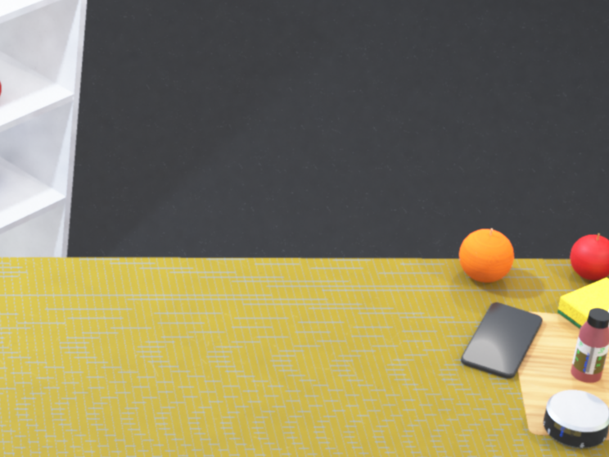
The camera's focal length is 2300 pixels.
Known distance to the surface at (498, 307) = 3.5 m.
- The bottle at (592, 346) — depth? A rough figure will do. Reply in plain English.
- The z-distance from the camera to the bottle at (592, 346) is 3.3 m.
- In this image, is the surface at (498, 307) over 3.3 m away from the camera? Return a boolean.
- true
